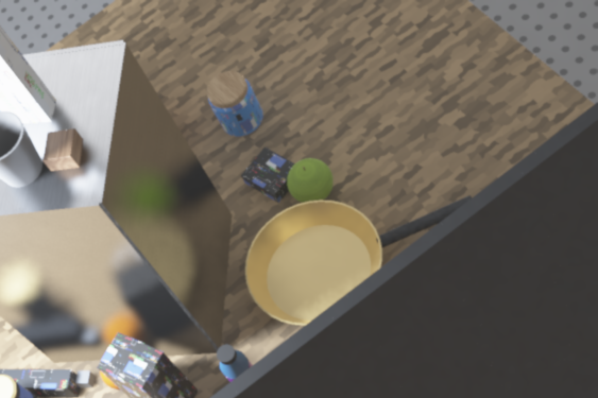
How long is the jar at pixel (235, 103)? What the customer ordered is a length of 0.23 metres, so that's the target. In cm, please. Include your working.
Distance ≈ 205.9 cm
Opposite edges: (220, 75), (249, 132)
Span in pixels = √((249 - 220)² + (132 - 75)²) = 64 px
Focal length ≈ 1100 px
Physical span = distance × span in pixels / focal length = 205.9 × 64 / 1100 = 12.0 cm
